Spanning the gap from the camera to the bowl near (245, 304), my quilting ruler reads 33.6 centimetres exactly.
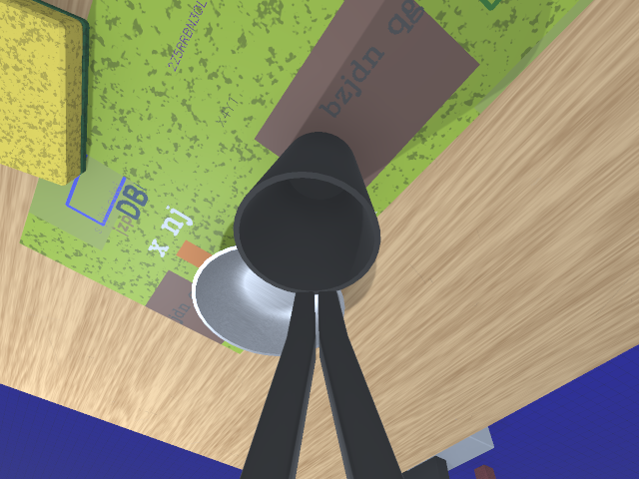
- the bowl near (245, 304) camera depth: 33.6 centimetres
